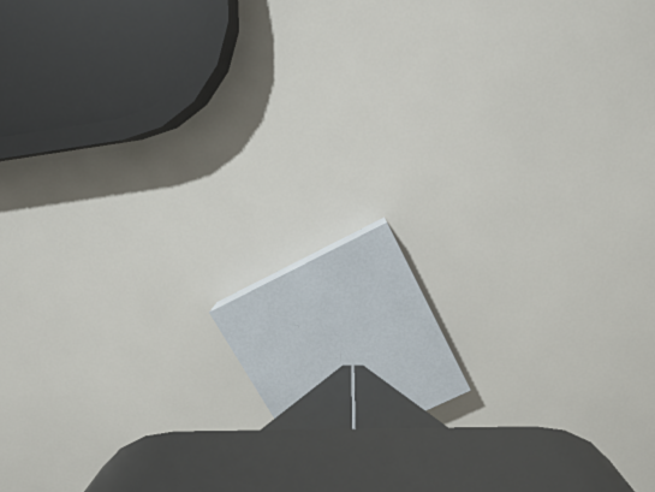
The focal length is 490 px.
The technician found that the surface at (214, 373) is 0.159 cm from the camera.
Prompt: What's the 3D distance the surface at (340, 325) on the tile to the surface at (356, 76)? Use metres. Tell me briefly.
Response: It comes to 0.071 m.

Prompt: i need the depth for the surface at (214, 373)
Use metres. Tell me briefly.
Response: It looks closer to 0.159 m, so I'd double-check that 0.159 cm.

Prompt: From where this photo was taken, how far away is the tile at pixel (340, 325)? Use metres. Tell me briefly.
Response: Around 0.144 m.

